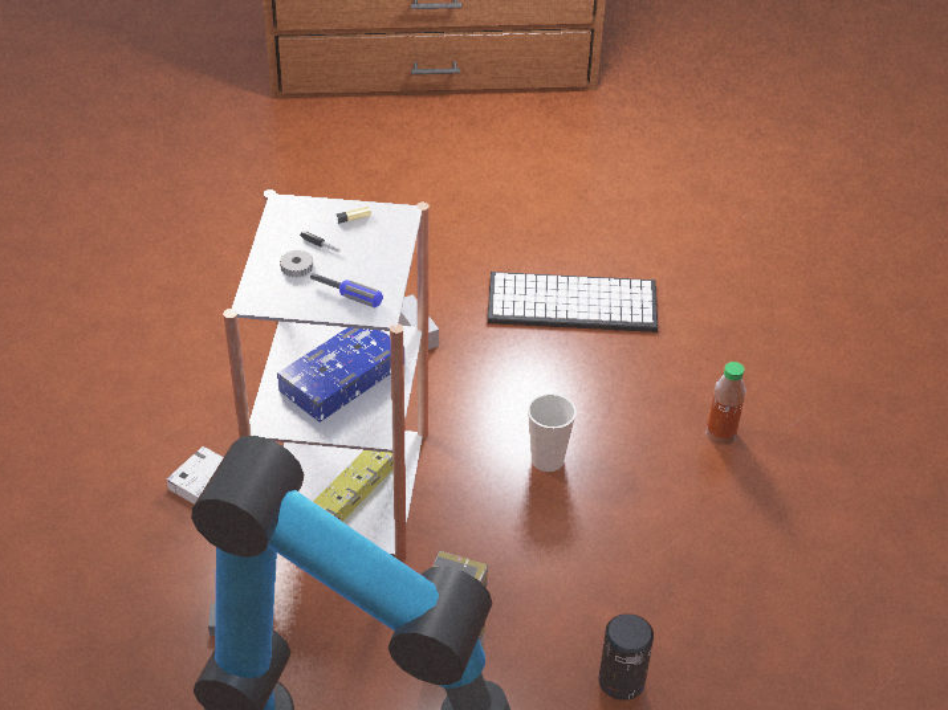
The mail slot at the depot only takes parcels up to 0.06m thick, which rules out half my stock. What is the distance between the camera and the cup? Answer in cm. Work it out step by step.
Real size ≈ 12.4 cm
Edges: (552, 394), (552, 470)
Apparent size = 470 − 394 = 76 px
Focal length ≈ 1500 px
Depth = focal length × real size / apparent size = 1500 × 12.4 / 76 = 244.7 cm
